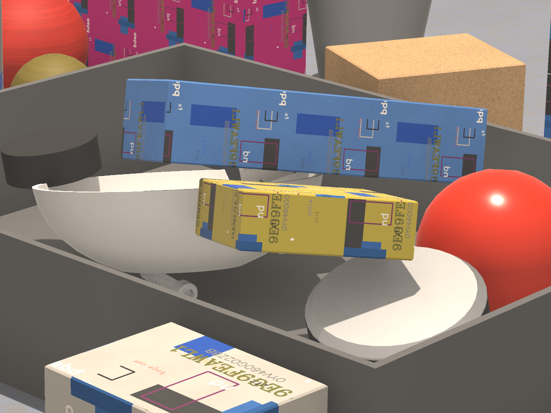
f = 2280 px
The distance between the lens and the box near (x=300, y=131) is 1.109 m.
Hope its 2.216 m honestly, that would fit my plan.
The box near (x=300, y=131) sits 1.109 m from the camera.
